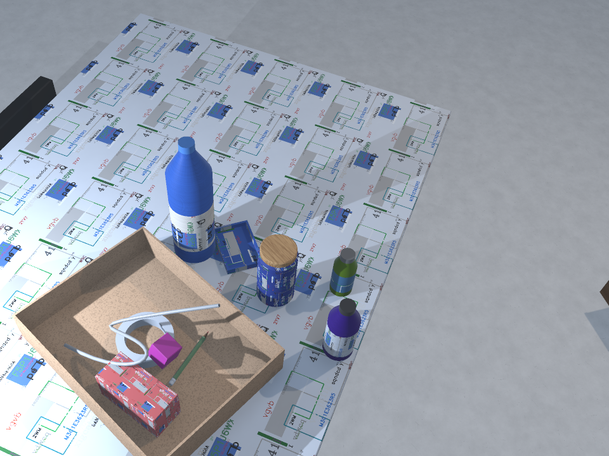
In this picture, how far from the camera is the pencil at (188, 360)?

123.8cm

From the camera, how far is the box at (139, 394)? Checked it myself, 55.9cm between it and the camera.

55.9cm

